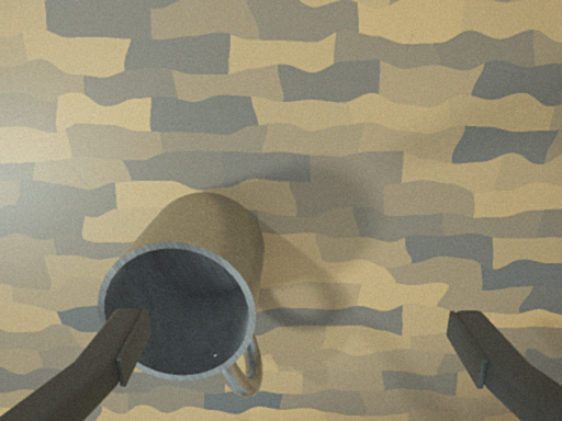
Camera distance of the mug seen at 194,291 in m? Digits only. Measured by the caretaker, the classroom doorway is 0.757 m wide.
0.272
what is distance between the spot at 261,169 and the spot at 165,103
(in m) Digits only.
0.064
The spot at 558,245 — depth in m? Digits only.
0.264
